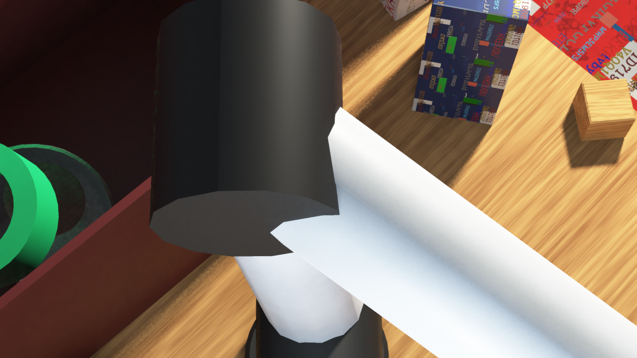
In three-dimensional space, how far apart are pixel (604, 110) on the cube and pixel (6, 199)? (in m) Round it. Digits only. 0.53
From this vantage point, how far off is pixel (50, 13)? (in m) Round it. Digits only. 1.08
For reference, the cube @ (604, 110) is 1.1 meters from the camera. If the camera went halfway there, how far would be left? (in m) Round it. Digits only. 0.55
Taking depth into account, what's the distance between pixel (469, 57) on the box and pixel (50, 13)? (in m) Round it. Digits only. 0.39
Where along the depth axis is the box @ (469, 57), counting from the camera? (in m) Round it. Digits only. 1.03
